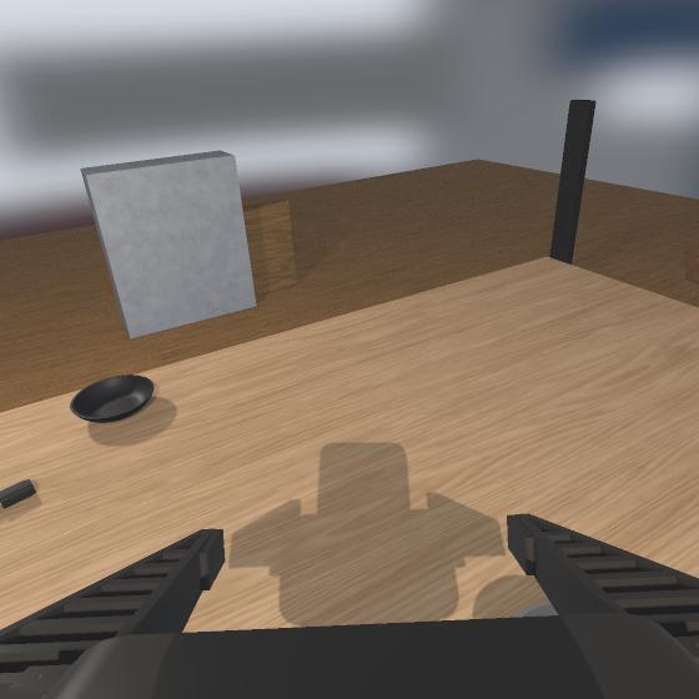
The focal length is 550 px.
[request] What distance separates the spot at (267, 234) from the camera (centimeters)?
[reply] 279.3cm
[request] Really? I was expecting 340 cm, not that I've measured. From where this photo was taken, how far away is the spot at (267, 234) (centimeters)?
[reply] 279.3cm
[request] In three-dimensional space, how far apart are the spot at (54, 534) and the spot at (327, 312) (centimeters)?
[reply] 220.6cm
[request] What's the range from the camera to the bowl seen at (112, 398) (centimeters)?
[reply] 67.9cm
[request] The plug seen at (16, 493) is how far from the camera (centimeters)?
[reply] 52.4cm
